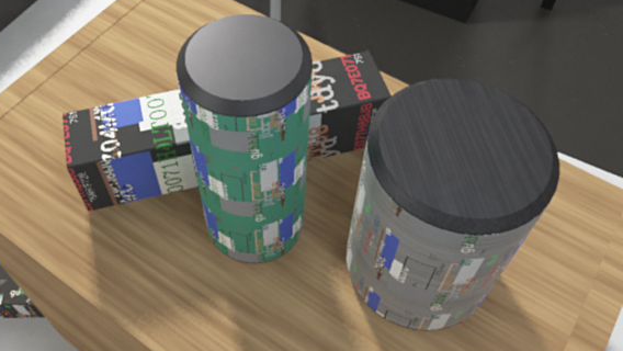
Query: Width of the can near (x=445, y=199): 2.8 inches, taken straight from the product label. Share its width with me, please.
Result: 2.8 inches
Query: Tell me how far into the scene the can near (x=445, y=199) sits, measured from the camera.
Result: 8.9 inches
